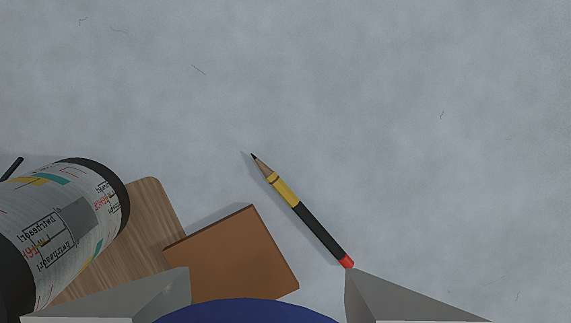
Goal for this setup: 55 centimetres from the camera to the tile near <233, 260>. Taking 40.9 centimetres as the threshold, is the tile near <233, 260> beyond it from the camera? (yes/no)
No.
